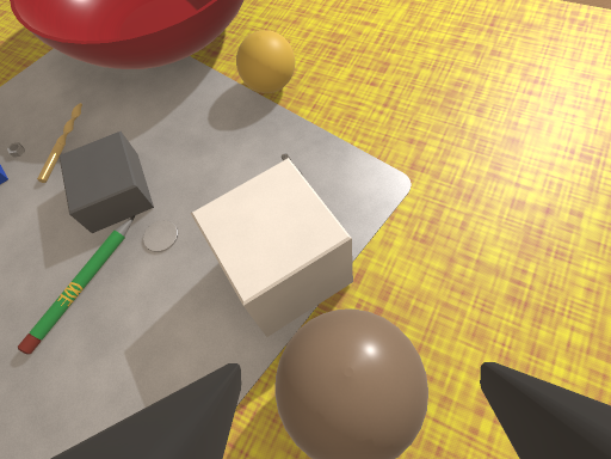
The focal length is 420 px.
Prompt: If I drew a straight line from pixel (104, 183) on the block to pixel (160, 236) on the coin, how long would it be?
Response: Around 47 millimetres.

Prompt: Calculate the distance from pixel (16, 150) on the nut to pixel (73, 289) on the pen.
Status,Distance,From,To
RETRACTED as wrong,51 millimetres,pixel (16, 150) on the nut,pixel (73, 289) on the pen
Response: Around 139 millimetres.

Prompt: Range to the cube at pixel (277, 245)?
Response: Around 197 millimetres.

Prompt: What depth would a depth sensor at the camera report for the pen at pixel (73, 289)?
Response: Around 255 millimetres.

